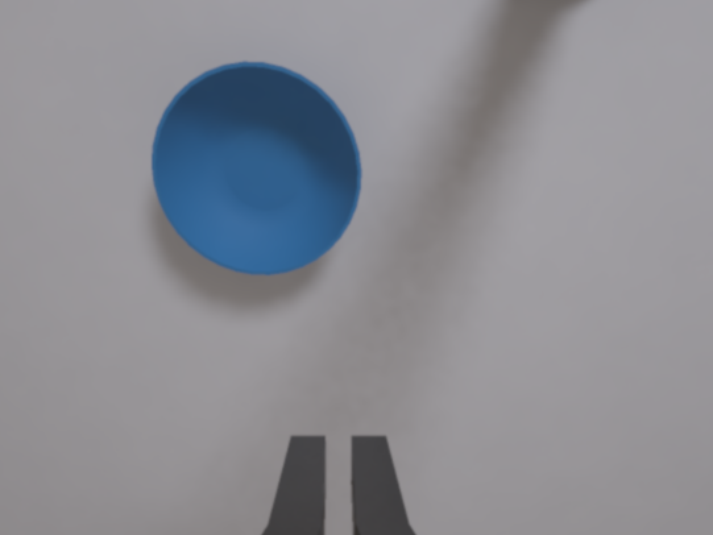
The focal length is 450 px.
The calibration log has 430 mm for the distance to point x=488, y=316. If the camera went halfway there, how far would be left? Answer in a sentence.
That comes to 215 mm.
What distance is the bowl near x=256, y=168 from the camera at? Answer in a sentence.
Measured from the camera, the bowl near x=256, y=168 is 368 mm away.
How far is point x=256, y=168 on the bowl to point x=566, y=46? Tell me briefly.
Straight-line distance, point x=256, y=168 on the bowl to point x=566, y=46: 257 mm.
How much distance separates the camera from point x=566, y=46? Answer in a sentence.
The distance from the camera to point x=566, y=46 is 357 mm.
